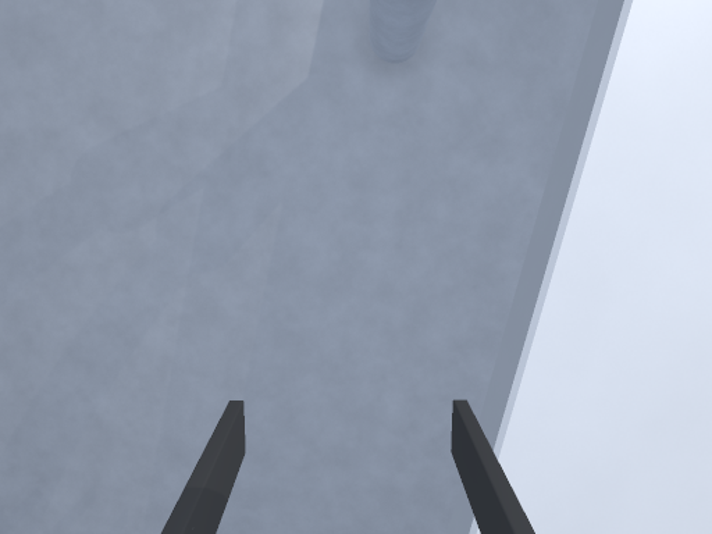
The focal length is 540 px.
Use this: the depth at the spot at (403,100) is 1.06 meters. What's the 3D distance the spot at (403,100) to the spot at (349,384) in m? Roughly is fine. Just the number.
0.6
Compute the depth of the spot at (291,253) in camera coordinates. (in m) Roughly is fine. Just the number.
1.12
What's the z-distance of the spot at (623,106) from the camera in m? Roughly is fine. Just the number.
0.2
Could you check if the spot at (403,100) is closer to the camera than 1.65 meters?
Yes.
